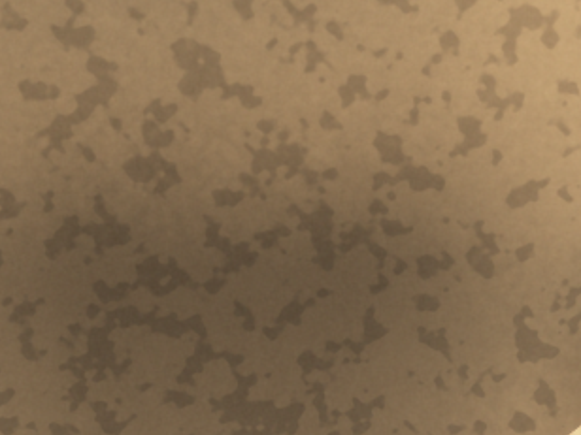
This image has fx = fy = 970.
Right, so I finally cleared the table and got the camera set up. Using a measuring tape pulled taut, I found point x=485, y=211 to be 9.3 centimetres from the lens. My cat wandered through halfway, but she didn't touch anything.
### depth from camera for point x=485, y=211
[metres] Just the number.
0.093

